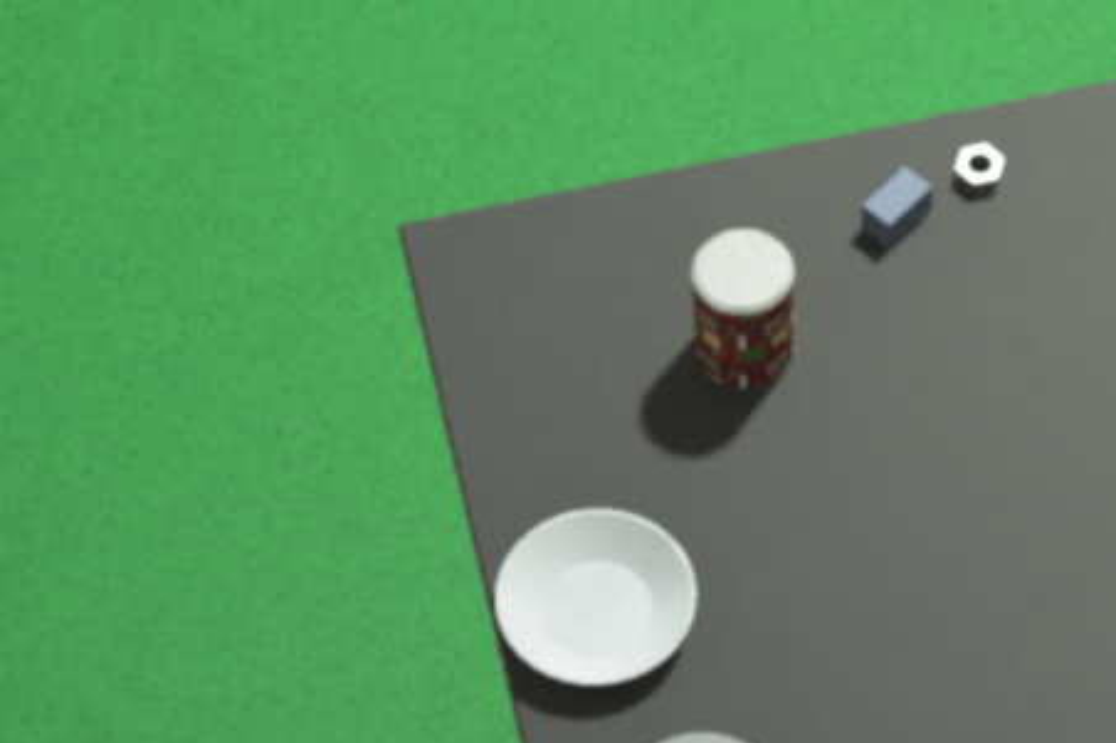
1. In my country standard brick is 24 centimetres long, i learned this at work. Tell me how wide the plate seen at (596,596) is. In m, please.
about 0.14 meters
